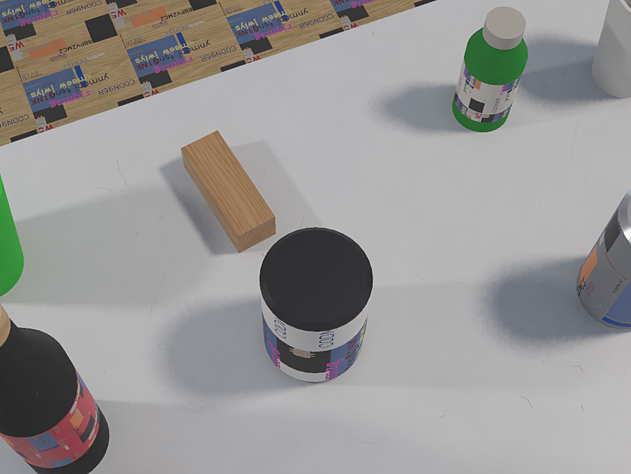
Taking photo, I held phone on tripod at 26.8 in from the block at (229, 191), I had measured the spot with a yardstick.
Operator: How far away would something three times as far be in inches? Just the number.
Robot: 80.4
